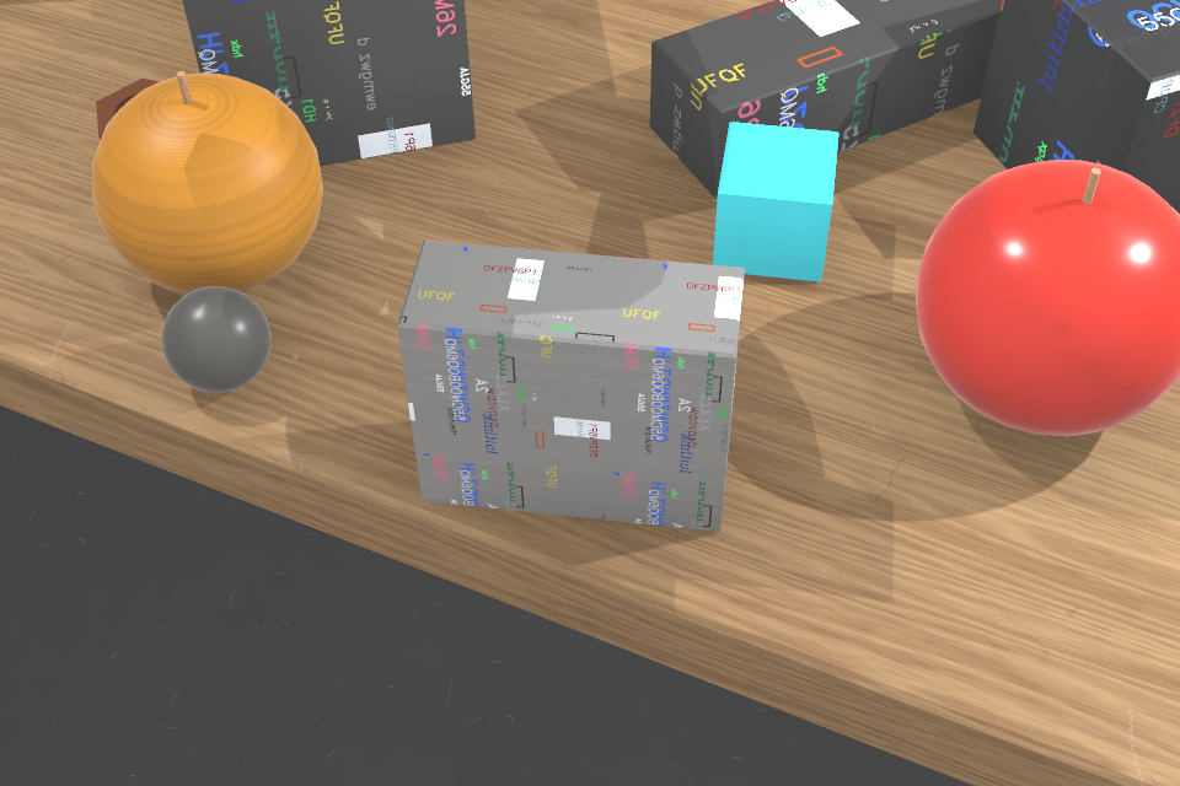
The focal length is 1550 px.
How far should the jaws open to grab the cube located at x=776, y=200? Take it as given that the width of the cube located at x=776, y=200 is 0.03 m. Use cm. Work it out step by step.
True size ~ 3.0 cm (given)
There's nothing to calculate: the width is 3.0 cm.
